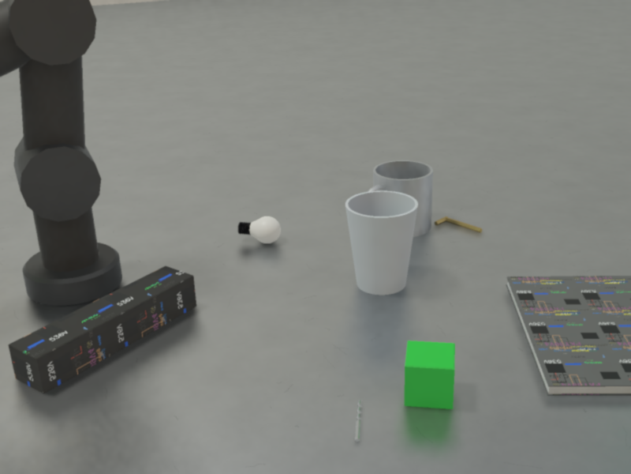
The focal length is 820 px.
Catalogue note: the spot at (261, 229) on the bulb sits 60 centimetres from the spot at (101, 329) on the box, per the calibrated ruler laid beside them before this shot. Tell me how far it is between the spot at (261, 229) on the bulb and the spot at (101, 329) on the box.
Straight line: 60 centimetres.
